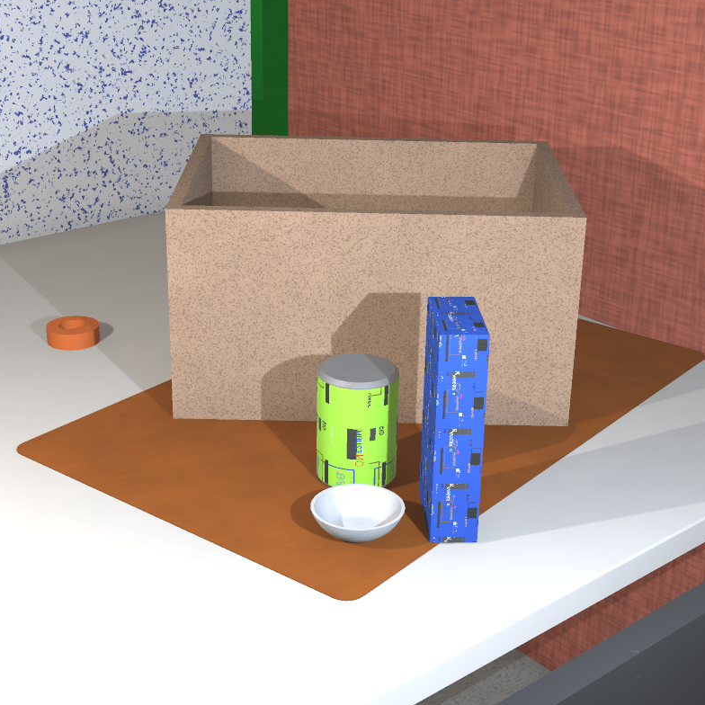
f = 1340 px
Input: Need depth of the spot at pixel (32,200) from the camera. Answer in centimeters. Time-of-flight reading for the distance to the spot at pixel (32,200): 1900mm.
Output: The stated value is 190 centimeters.
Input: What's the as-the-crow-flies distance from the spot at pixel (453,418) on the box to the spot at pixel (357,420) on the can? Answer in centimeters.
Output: It comes to 12.3 centimeters.
